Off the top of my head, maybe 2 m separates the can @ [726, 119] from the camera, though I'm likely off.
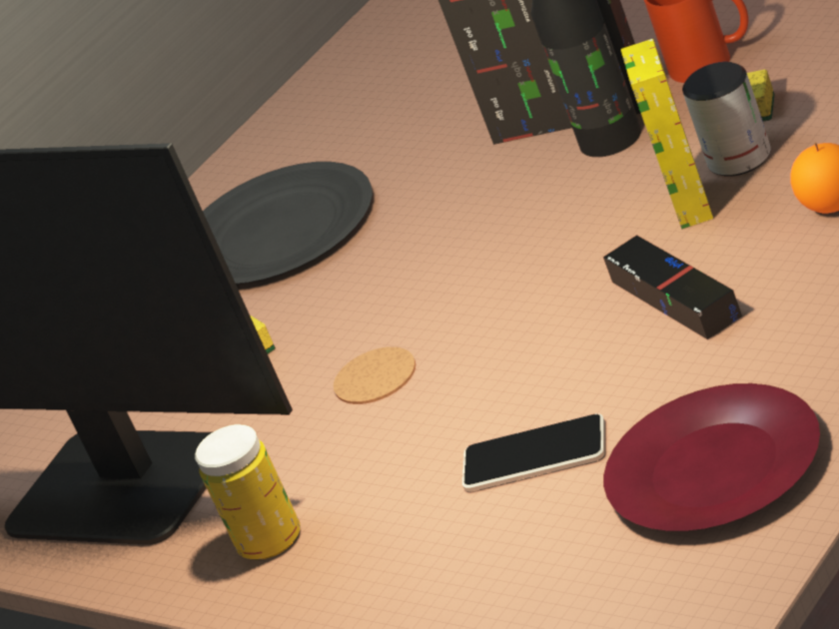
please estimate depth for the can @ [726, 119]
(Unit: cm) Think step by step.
True size: about 7.2 cm
Endpoints: (696, 129), (757, 108)
Size in pixels = sqrt((757 - 696)^2 + (129 - 108)^2) = 65 px
Focal length: about 2800 px
Depth = focal length * true size / size in pixels = 2800 * 7.2 / 65 = 310.2 cm
